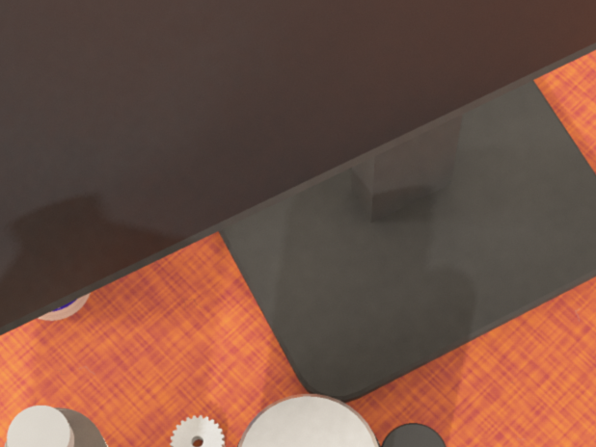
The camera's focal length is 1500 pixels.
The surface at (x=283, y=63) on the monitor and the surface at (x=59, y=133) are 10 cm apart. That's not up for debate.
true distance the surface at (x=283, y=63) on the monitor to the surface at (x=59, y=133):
10 cm.
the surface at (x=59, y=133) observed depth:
58.5 cm.
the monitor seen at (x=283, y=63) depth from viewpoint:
62.4 cm.
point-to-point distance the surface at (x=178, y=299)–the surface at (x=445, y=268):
15.3 cm.
